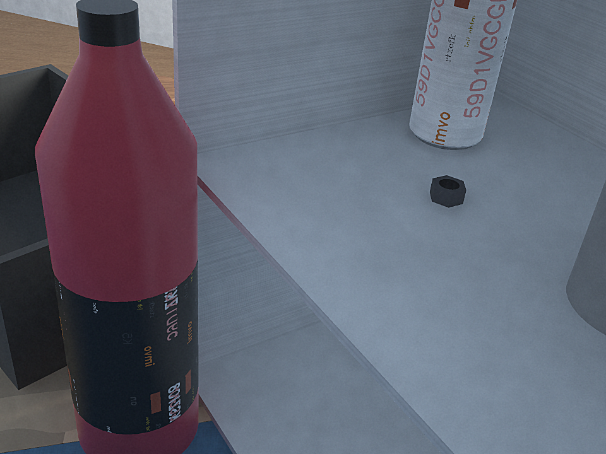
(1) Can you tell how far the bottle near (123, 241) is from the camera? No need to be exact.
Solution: 38 centimeters
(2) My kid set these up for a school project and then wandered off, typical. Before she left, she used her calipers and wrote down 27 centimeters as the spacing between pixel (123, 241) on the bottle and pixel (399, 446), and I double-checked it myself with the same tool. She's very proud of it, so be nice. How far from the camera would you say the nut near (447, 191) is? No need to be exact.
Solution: 43 centimeters
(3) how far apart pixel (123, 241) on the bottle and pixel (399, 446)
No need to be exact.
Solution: 27 centimeters
